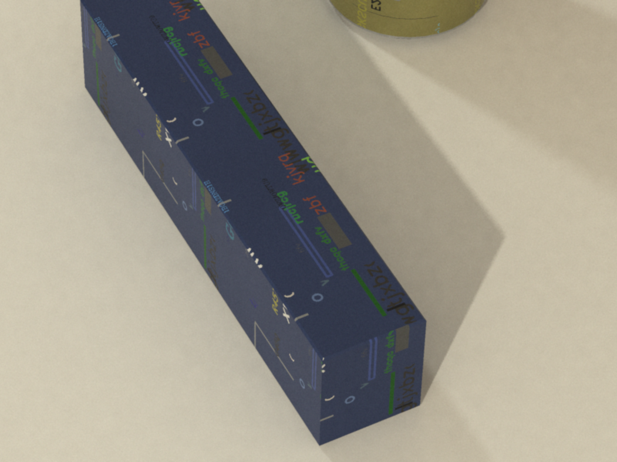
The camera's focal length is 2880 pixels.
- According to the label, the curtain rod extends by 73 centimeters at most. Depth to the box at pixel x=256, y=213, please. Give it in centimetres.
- About 100.3 centimetres from the camera.
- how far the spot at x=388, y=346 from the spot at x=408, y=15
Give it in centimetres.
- Approximately 18.9 centimetres.
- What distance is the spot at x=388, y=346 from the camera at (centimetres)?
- I'd estimate 97.2 centimetres.
